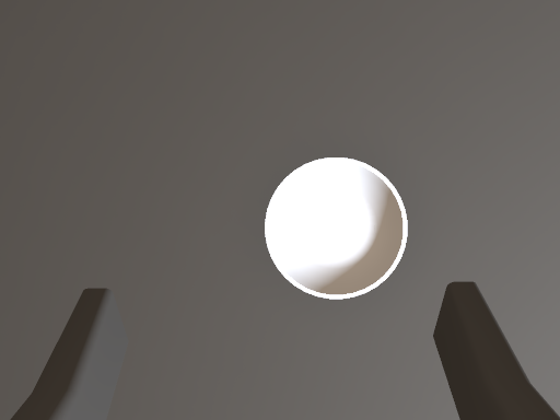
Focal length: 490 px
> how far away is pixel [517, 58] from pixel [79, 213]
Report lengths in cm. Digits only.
35.6
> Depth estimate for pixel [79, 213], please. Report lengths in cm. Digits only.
39.6
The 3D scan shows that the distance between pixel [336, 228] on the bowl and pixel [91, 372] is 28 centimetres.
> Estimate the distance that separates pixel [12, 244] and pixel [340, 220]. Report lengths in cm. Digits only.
26
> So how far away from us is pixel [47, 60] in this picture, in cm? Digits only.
38.8
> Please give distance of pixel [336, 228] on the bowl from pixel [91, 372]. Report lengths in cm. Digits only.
28
